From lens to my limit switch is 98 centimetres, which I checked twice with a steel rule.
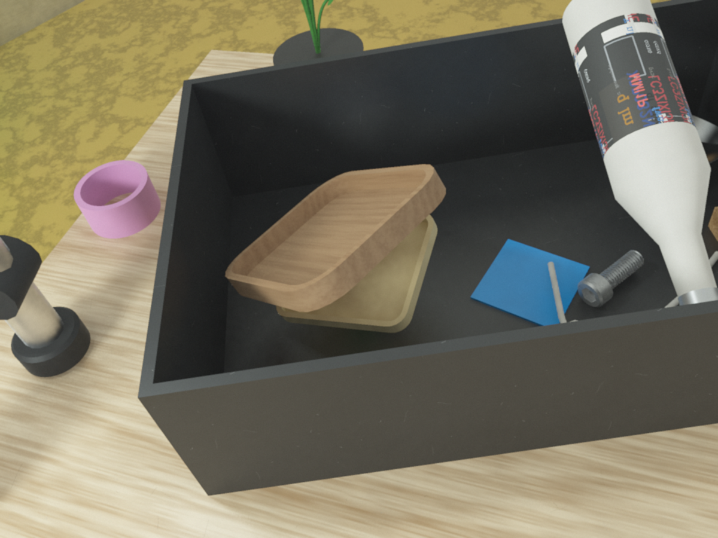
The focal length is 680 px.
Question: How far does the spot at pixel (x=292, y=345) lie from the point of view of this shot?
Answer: 70 centimetres

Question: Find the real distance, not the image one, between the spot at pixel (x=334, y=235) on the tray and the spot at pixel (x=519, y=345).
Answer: 22.1 centimetres

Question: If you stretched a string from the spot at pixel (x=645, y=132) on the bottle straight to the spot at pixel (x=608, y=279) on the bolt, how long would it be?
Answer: 17.3 centimetres

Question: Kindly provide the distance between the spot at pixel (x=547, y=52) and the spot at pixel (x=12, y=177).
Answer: 176.5 centimetres

